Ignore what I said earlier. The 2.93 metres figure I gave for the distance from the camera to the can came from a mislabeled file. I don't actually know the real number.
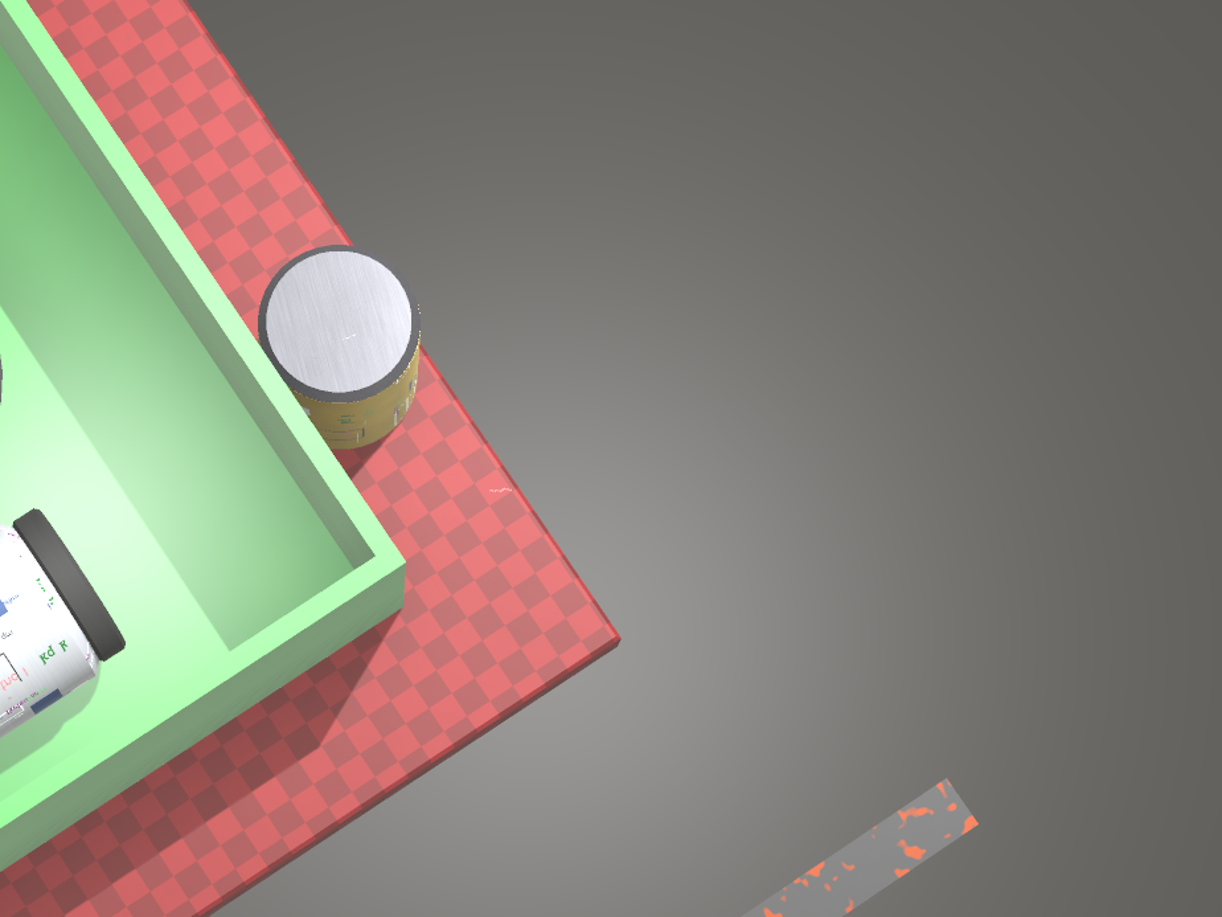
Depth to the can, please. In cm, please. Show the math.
Real size ≈ 7.1 cm
Opposite edges: (285, 383), (414, 295)
Size in the image = √((414 − 285)² + (383 − 295)²) = 156 px
Focal length ≈ 3620 px
Depth = focal length × real size ÷ size in the image = 3620 × 7.1 ÷ 156 = 164.8 cm
